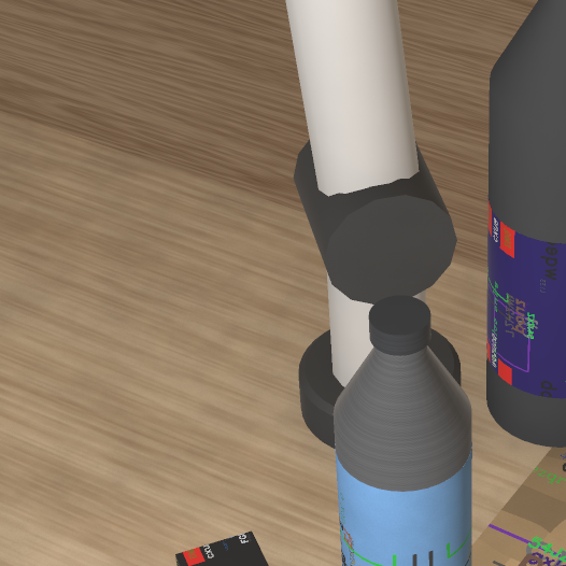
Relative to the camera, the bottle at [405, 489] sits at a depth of 95.8 cm.
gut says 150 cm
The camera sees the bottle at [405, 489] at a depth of 95.8 cm.
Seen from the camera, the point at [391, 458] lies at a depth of 94.6 cm.
